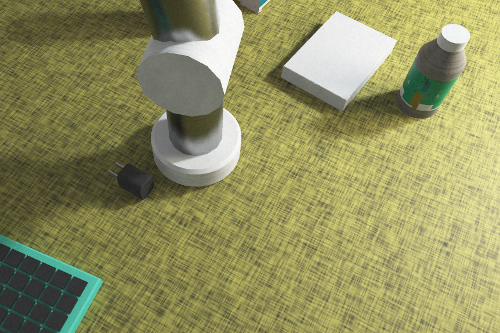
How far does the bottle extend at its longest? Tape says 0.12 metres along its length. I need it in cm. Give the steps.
True size ≈ 12.0 cm (your figure)
No estimate is needed, so the answer is 12.0 cm.
